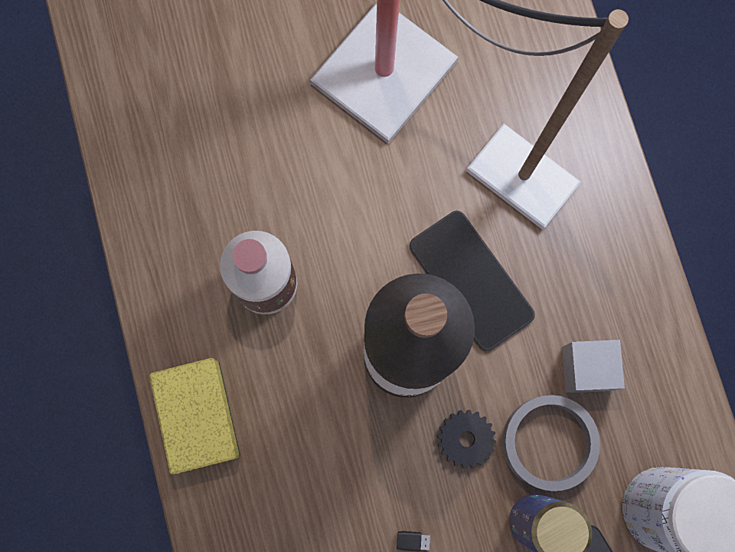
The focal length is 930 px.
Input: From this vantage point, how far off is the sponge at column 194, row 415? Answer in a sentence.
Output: That's 922mm.
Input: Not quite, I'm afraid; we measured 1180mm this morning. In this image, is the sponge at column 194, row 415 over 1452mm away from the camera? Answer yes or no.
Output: No.
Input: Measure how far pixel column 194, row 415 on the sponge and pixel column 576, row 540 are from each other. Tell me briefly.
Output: Straight line: 487mm.
